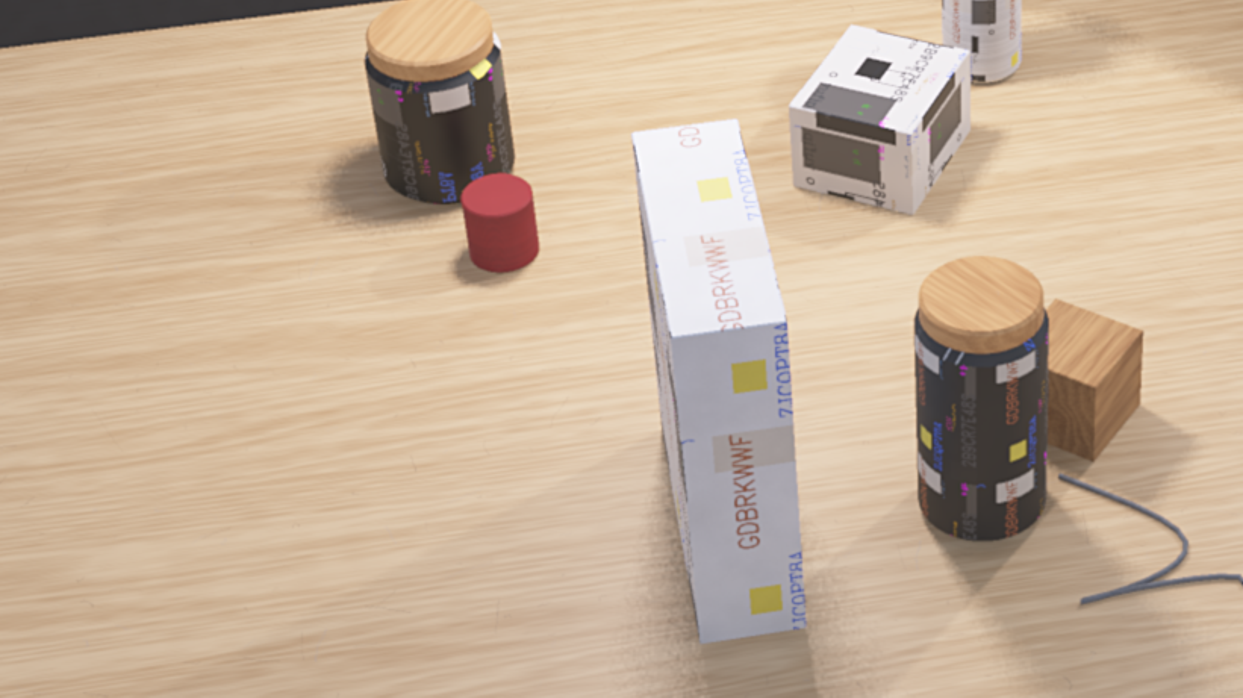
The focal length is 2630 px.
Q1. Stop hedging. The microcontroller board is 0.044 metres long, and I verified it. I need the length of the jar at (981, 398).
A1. 0.16 metres

